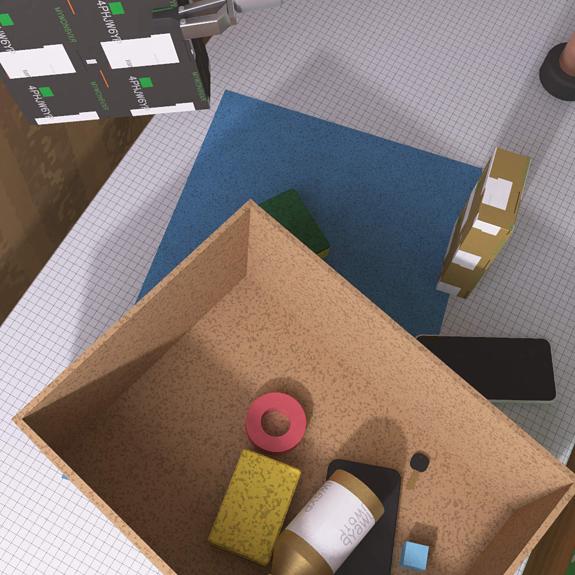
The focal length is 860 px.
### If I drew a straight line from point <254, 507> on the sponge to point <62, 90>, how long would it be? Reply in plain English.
About 0.458 m.

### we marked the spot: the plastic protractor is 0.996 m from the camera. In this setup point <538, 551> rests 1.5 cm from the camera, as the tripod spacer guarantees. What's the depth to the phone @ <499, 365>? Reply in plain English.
Roughly 0.961 m.

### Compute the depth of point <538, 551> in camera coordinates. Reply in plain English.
That 1.5 cm doesn't fit this picture. I'd estimate 1.497 m.

